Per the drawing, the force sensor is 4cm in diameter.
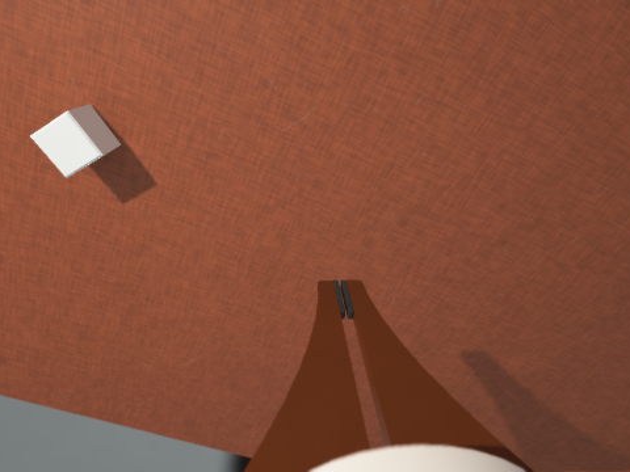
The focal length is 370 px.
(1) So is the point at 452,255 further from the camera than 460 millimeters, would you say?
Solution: no
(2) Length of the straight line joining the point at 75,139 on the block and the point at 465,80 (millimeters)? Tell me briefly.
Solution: I get 239 millimeters.
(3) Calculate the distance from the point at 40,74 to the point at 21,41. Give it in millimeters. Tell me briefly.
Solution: It's about 19 millimeters.
